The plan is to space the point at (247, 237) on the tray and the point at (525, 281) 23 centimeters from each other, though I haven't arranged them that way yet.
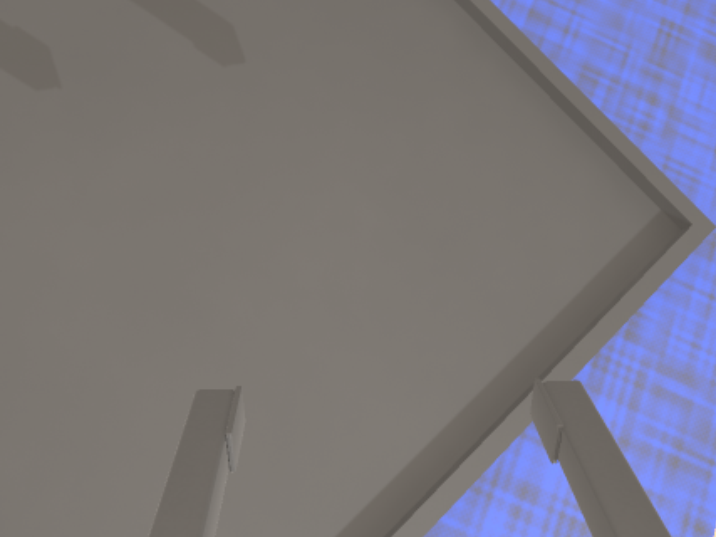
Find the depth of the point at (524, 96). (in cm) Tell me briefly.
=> The depth of the point at (524, 96) is 27.7 centimeters.
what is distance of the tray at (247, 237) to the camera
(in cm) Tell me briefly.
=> The tray at (247, 237) is at a depth of 24.4 centimeters.
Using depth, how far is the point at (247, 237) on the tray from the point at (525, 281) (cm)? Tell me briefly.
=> The point at (247, 237) on the tray and the point at (525, 281) are 11.3 centimeters apart.
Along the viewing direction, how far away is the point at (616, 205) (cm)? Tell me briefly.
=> The distance between the lens and the point at (616, 205) is 27 centimeters.
